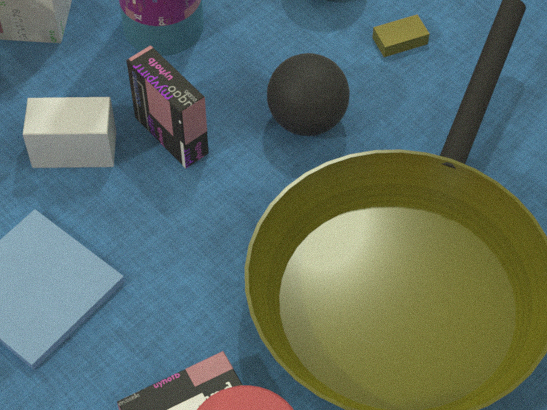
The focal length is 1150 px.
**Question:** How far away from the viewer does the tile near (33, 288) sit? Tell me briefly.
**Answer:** Roughly 0.914 metres from the viewpoint.

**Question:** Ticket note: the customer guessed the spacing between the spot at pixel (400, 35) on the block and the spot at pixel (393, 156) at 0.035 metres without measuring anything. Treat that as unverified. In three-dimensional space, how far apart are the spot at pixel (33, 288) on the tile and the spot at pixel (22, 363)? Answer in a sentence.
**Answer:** My estimate is 0.062 metres.

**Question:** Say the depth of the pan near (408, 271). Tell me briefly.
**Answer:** 0.931 metres or so.

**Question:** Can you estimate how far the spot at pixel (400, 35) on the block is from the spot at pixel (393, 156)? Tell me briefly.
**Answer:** Just about 0.162 metres.

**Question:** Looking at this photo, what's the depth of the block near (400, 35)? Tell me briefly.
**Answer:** 1.06 metres or so.

